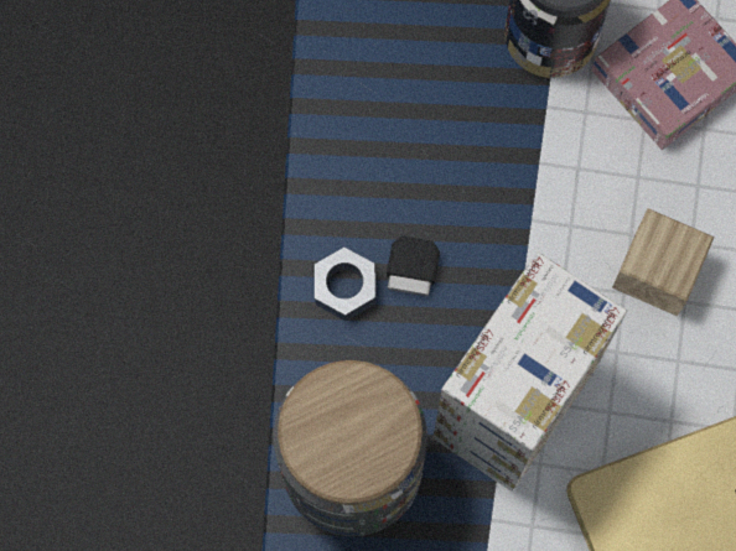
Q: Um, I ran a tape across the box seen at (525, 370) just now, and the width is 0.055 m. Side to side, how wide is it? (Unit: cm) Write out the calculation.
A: Actual span = 5.5 cm (given)
There's nothing to calculate: the width is 5.5 cm.
